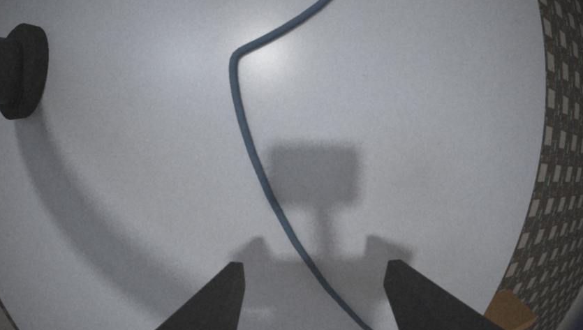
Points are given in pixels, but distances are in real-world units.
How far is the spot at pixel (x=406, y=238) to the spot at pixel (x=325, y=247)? About 61 mm
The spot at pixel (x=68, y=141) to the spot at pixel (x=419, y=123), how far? About 263 mm
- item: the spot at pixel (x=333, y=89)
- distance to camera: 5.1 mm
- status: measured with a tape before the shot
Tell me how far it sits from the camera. 5.1 mm can't be right. It looks like about 142 mm.
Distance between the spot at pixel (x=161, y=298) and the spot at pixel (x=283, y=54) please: About 215 mm
